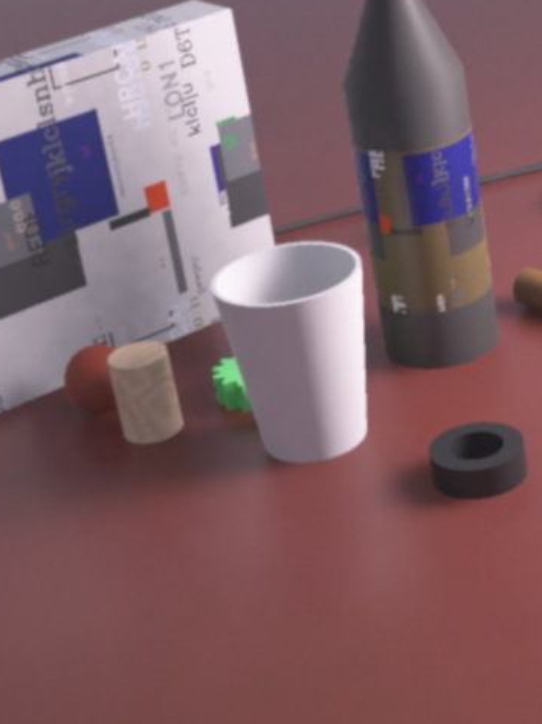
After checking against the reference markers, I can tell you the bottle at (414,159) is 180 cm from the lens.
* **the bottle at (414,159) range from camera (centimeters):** 180
